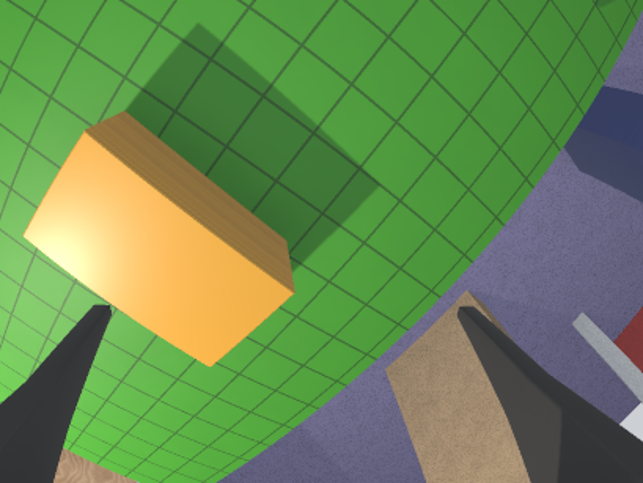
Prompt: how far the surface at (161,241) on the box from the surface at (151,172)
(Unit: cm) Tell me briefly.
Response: That's roughly 3.6 cm.

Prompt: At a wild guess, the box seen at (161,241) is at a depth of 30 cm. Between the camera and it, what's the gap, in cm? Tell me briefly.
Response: Close to 18.8 cm.

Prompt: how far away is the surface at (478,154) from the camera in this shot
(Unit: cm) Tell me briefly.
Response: About 26.8 cm.

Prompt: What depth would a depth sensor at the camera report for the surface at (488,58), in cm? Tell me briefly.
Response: The depth is 23.6 cm.

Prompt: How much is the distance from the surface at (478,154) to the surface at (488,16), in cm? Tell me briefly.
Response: ~9.9 cm

